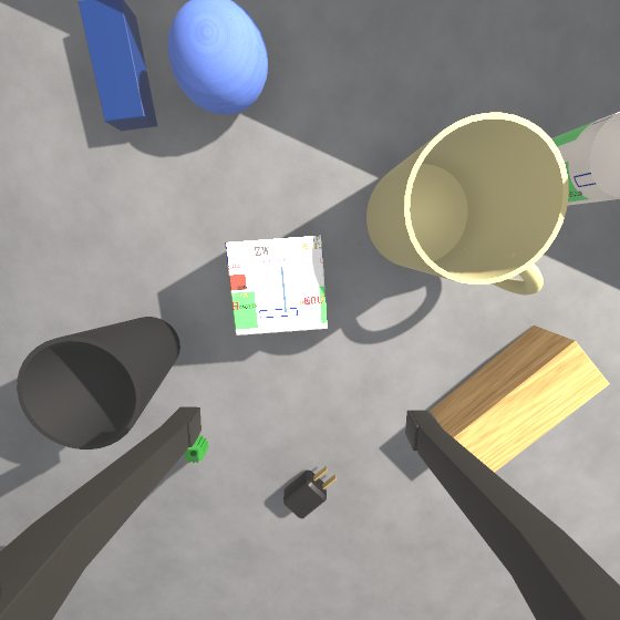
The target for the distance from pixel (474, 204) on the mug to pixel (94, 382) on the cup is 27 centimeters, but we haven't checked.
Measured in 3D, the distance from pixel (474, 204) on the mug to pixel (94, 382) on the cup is 33.2 centimeters.
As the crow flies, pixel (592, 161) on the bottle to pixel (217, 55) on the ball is 23.2 centimeters.
